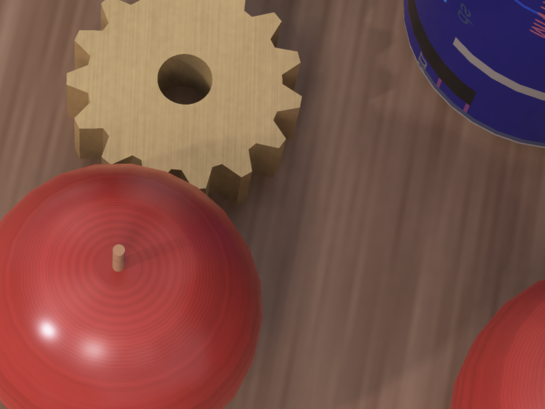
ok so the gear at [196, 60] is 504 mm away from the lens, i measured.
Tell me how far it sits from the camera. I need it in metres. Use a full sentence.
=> The distance between the lens and the gear at [196, 60] is 0.504 meters.
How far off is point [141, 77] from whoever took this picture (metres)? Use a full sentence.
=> Along the camera's viewing axis, point [141, 77] is 0.499 meters out.
